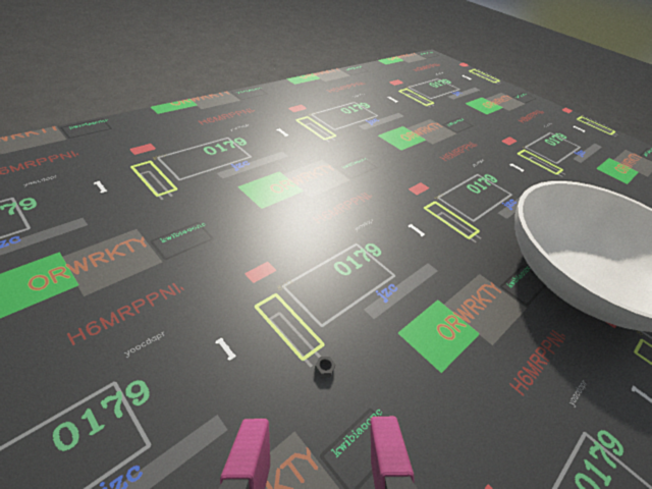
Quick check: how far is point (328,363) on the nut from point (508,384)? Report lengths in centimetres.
Around 10.4 centimeters.
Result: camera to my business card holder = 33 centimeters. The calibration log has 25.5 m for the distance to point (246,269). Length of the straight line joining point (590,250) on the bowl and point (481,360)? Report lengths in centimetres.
Just about 16.1 centimeters.
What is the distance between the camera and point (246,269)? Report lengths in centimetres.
I think there's been a mix-up: it looks like 25.5 centimeters, not 25.5 m.
